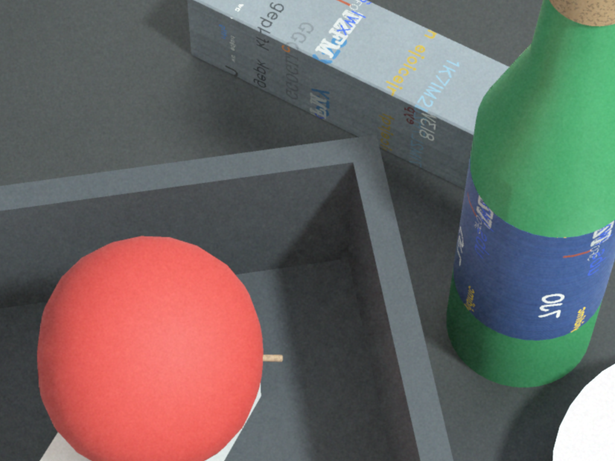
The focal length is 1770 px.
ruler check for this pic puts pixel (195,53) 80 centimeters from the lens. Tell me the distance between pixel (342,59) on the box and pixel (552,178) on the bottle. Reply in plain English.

Straight-line distance, pixel (342,59) on the box to pixel (552,178) on the bottle: 17.9 centimeters.

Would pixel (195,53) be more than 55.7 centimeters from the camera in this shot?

yep

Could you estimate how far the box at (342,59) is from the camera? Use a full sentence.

Along the camera's viewing axis, the box at (342,59) is 75 centimeters out.

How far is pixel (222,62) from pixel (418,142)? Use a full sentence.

The Euclidean distance from pixel (222,62) to pixel (418,142) measures 10.1 centimeters.

